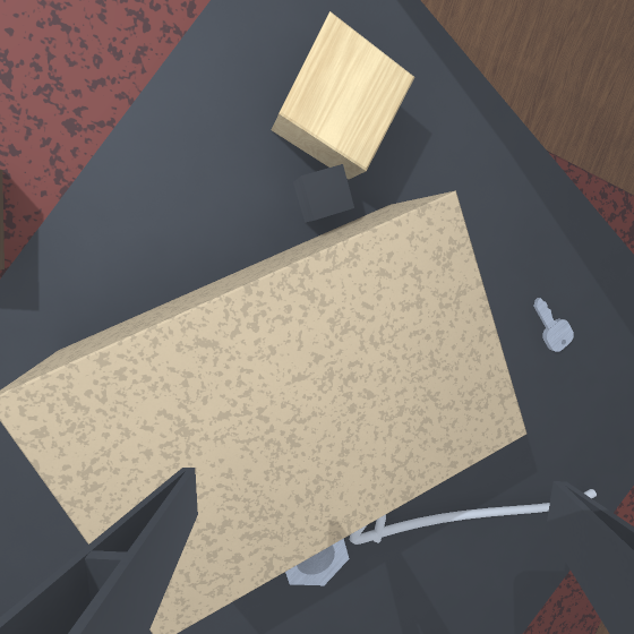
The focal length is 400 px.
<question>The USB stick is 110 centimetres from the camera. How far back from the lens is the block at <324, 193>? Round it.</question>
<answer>20 centimetres</answer>
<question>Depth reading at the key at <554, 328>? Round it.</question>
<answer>27 centimetres</answer>
